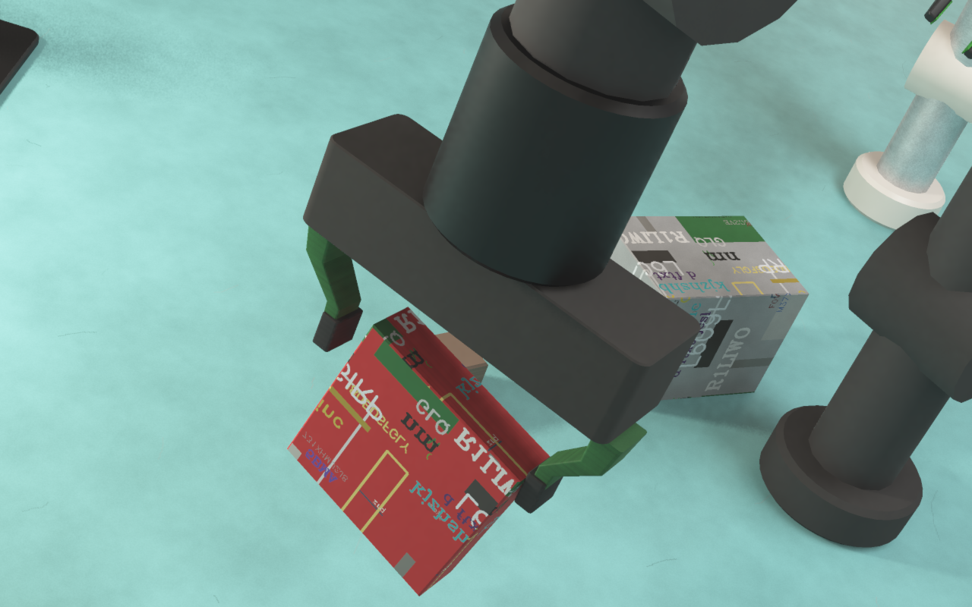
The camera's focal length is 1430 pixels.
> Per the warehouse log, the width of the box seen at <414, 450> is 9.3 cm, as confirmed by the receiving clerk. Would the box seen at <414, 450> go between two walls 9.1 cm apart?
nope
